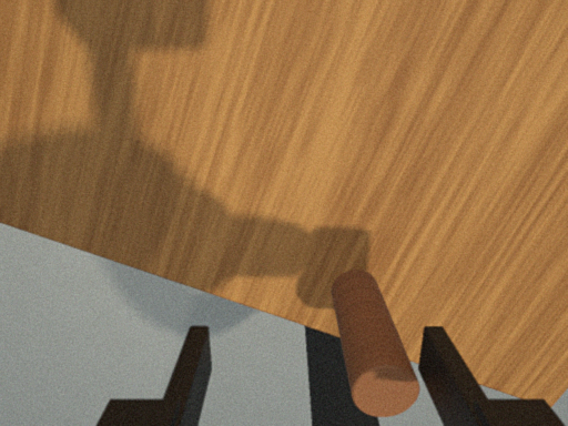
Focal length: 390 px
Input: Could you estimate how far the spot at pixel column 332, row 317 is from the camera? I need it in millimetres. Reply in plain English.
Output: 194 mm, roughly.
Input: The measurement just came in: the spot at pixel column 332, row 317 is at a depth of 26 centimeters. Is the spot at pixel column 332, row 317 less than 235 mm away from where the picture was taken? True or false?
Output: false
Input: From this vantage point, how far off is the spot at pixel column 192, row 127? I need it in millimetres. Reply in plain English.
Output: 216 mm from the camera.
